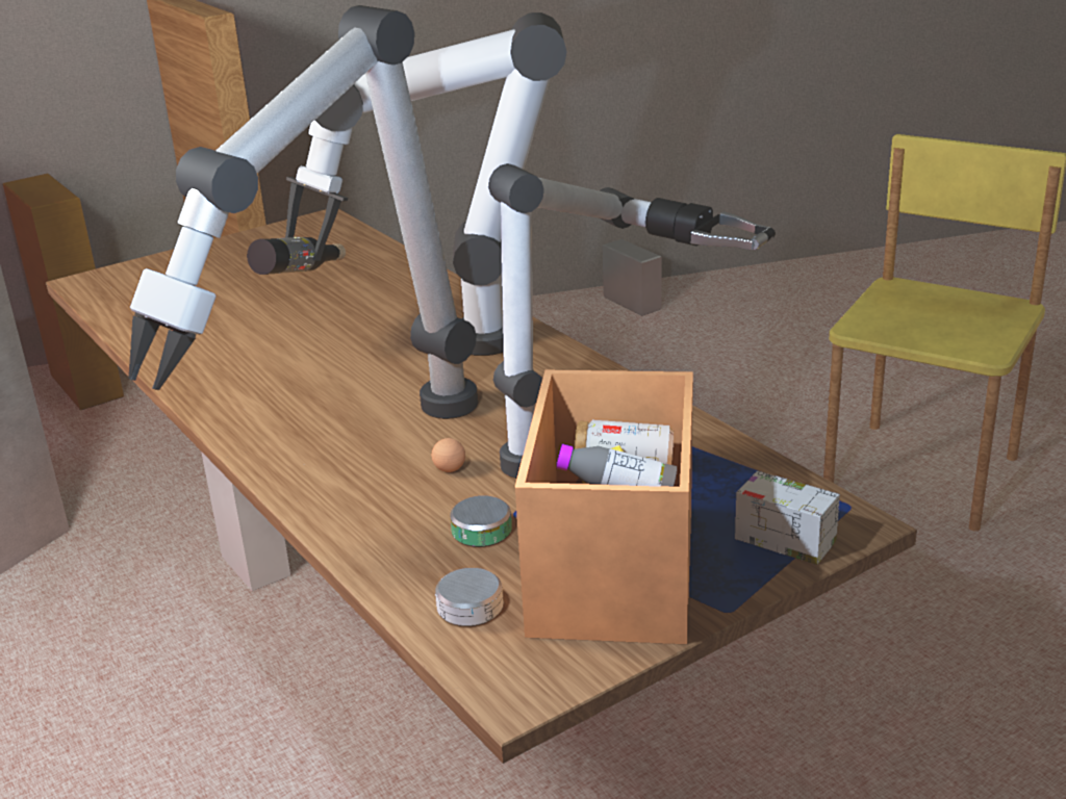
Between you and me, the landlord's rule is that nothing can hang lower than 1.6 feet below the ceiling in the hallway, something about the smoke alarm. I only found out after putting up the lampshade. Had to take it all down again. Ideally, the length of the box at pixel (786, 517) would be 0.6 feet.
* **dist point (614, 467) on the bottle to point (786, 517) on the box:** 1 foot
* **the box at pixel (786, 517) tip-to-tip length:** 0.4 feet
